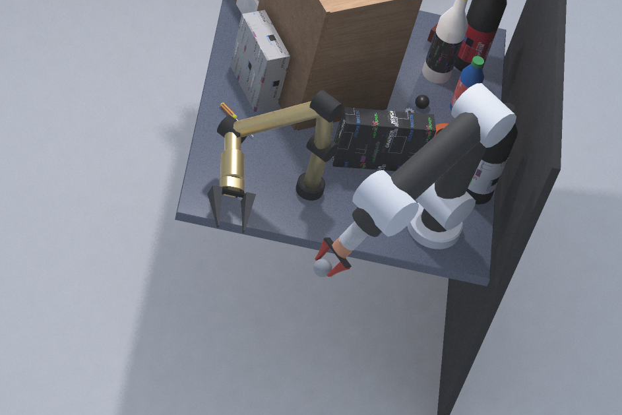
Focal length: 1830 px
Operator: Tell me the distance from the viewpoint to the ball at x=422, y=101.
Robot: around 15.4 ft
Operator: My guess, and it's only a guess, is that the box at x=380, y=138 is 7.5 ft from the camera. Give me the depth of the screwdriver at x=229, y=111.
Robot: around 15 ft
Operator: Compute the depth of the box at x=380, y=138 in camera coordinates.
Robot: around 14.7 ft
